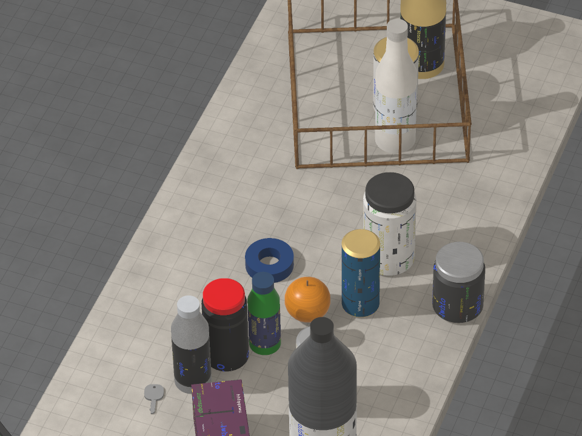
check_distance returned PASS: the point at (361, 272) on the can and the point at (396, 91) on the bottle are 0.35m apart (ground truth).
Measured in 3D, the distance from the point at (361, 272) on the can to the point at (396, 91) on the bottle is 0.35m.
